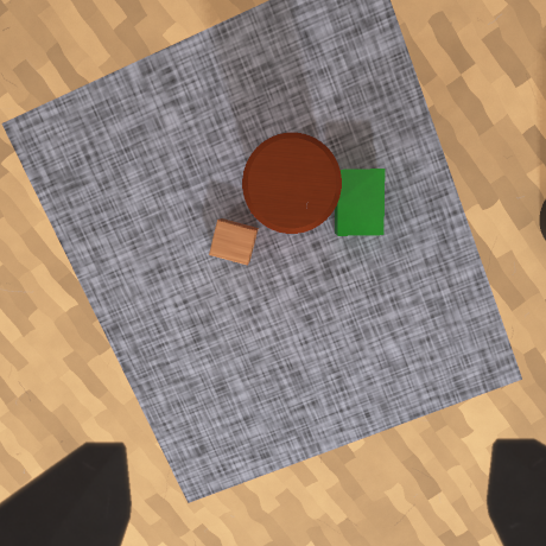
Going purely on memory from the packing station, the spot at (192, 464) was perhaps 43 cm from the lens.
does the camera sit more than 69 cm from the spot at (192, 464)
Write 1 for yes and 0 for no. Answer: 0
